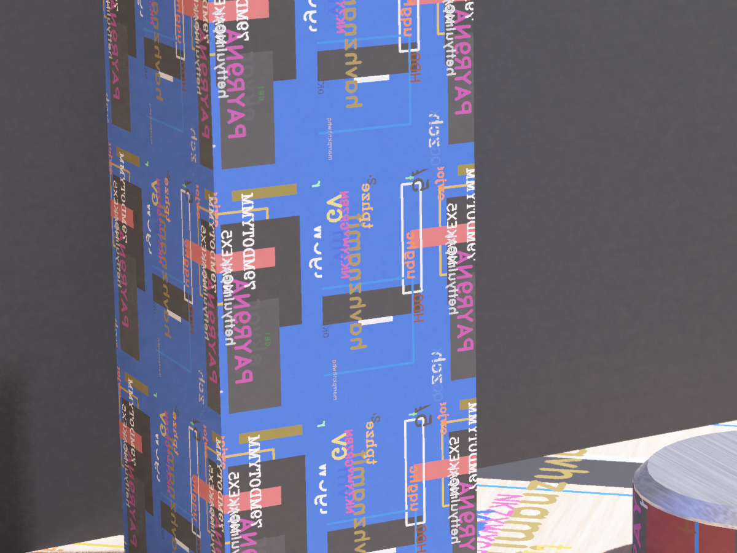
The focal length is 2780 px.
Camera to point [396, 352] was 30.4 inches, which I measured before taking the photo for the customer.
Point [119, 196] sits 31.7 inches from the camera.
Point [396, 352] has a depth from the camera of 30.4 inches.
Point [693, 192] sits 38.3 inches from the camera.
